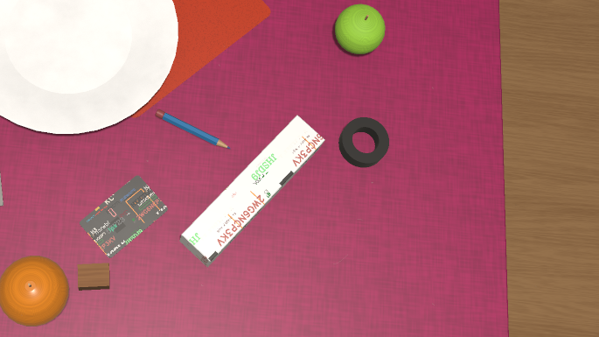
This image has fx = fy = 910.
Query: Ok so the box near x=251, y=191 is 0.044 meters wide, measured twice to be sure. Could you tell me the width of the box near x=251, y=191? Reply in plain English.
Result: Width-wise, the box near x=251, y=191 comes in at 0.044 meters.
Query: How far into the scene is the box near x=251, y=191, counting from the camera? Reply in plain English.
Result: Relative to the camera, the box near x=251, y=191 sits at a depth of 1.017 meters.
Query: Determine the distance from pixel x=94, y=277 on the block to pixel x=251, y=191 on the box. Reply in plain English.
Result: Pixel x=94, y=277 on the block and pixel x=251, y=191 on the box are 0.195 meters apart.
